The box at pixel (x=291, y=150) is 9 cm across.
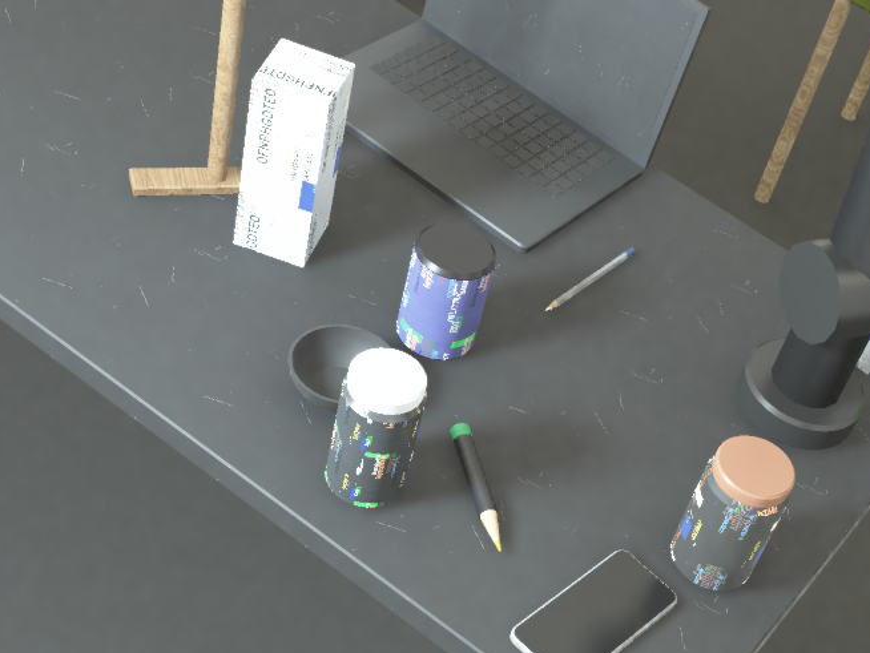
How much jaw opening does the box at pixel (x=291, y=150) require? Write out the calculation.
True size ≈ 9.0 cm (your figure)
Answer: 9.0 cm
